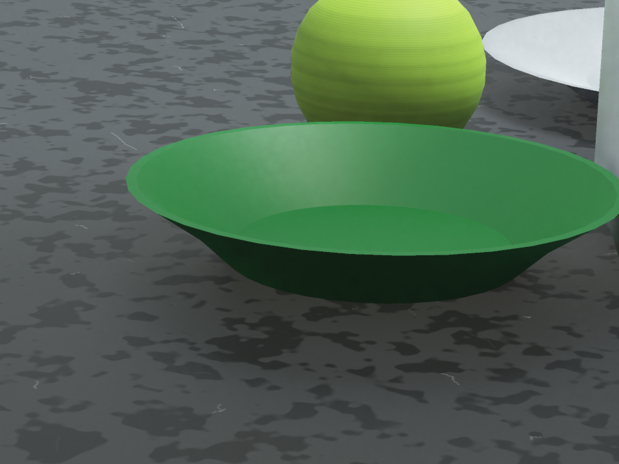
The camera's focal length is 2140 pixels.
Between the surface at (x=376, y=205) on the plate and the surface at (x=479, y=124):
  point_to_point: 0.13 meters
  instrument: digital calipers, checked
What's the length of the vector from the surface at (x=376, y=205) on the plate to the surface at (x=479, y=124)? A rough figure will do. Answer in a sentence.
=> The direct distance between the surface at (x=376, y=205) on the plate and the surface at (x=479, y=124) works out to 0.13 meters.
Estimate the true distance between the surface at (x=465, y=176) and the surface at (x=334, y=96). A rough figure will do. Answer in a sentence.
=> Measured point to point, the surface at (x=465, y=176) and the surface at (x=334, y=96) are 0.06 meters apart.
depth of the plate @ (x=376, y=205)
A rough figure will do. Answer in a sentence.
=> The plate @ (x=376, y=205) sits 0.65 meters from the camera.
